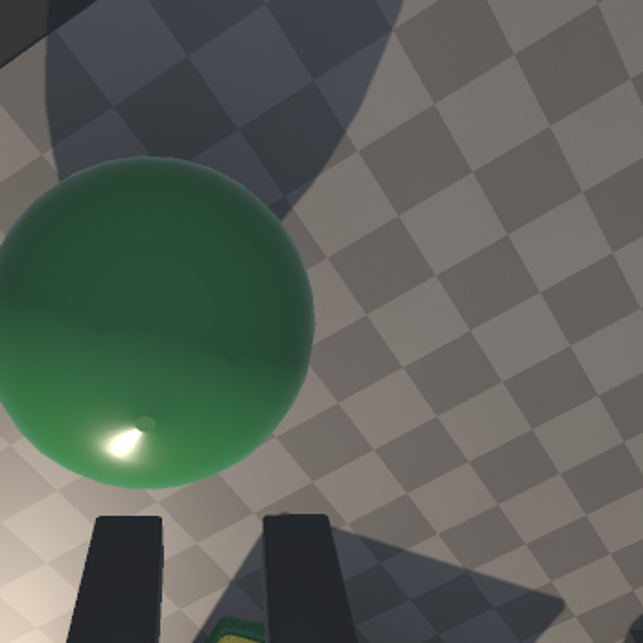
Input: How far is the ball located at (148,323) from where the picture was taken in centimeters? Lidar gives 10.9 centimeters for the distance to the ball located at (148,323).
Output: 10.9 centimeters
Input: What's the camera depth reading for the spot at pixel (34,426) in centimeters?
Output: roughly 11.7 centimeters
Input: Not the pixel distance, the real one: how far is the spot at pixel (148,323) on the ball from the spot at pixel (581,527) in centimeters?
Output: roughly 12.9 centimeters
